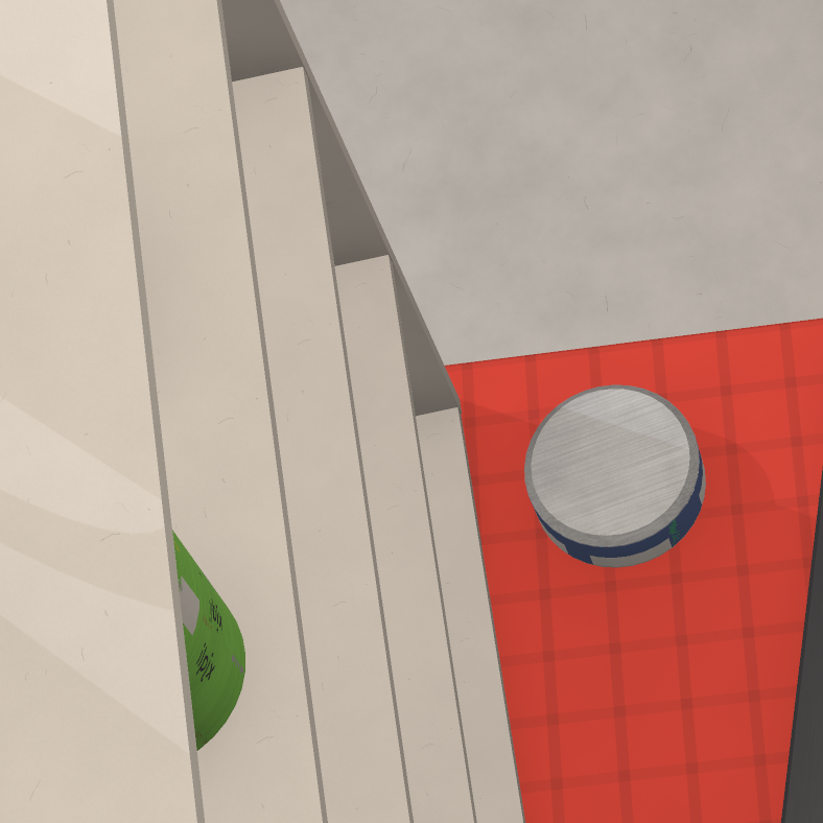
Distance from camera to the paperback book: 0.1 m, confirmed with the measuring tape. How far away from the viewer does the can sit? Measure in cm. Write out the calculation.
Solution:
Actual span: about 8.4 cm
Edges: (531, 501), (699, 451)
Apparent span = sqrt((699 - 531)^2 + (501 - 451)^2) = 175 px
Focal length: about 3130 px
Distance = focal length * actual span / apparent span = 3130 * 8.4 / 175 = 150.2 cm
